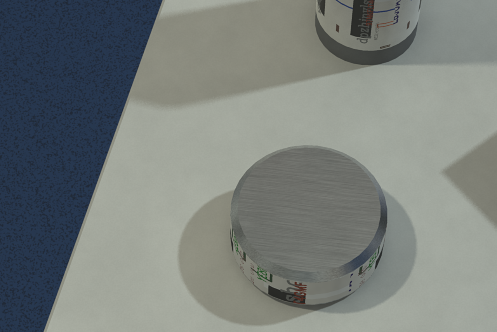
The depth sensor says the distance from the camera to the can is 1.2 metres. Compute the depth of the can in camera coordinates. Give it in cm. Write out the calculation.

Depth ≈ 120.0 cm, as given
Answer: 120.0 cm
